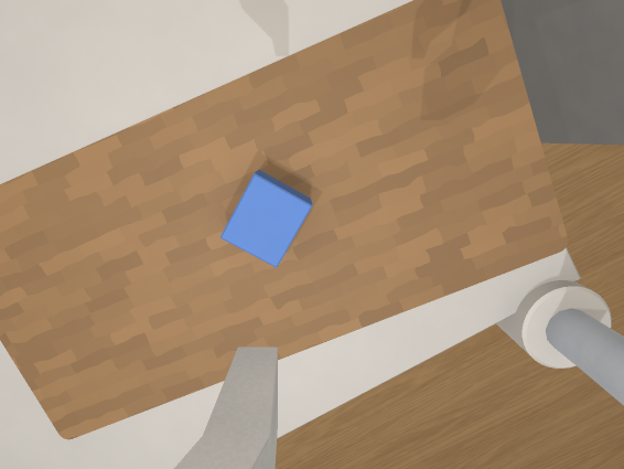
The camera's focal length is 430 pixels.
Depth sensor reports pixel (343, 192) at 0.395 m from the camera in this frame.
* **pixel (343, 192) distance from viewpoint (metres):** 0.395
